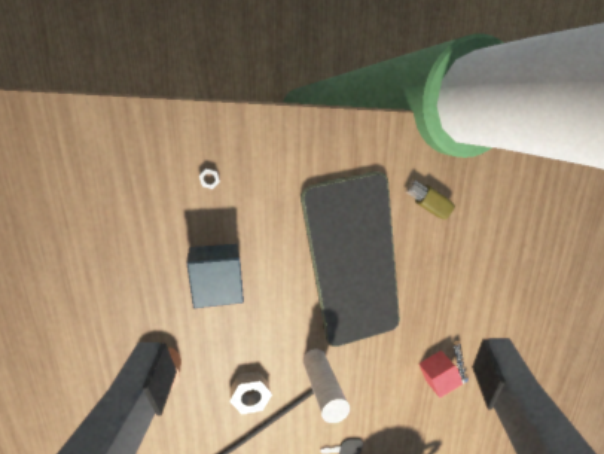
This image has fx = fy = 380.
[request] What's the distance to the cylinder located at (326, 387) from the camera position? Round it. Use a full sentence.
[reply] The camera is separated from the cylinder located at (326, 387) by 31 cm.
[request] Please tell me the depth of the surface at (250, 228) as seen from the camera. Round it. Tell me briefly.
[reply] The surface at (250, 228) sits 32 cm from the camera.
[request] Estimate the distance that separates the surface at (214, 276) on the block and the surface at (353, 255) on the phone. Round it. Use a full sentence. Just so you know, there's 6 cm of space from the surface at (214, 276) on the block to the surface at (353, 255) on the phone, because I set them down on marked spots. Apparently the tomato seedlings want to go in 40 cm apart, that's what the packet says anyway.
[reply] The 3D distance between the surface at (214, 276) on the block and the surface at (353, 255) on the phone comes to 6 cm.
